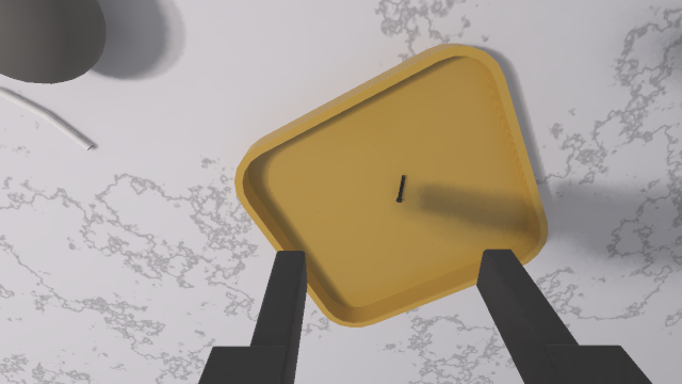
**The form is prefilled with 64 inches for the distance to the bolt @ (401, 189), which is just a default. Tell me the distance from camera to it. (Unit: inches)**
10.5 inches.

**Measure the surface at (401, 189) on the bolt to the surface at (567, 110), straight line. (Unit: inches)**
5 inches.

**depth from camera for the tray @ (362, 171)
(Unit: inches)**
10.3 inches.

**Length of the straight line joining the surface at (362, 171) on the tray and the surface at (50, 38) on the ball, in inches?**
7.5 inches.

